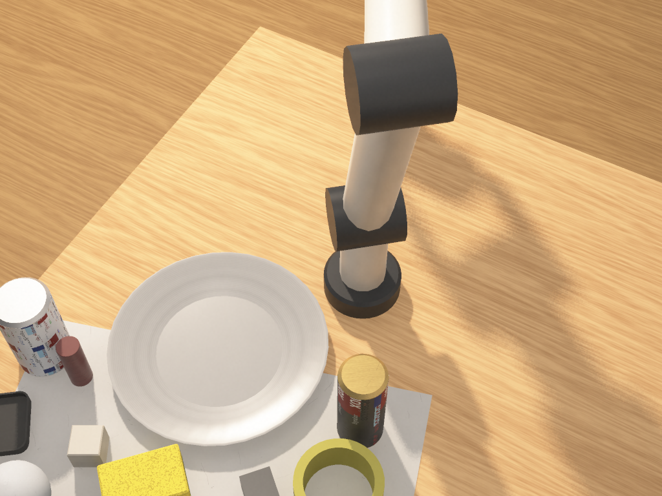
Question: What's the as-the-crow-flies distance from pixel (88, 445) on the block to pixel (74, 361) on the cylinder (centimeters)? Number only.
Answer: 9.7

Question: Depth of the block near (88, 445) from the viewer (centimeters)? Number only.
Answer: 103.8

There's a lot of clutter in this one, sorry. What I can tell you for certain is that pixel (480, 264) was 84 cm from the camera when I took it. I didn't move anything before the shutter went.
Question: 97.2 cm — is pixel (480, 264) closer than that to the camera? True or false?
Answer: true

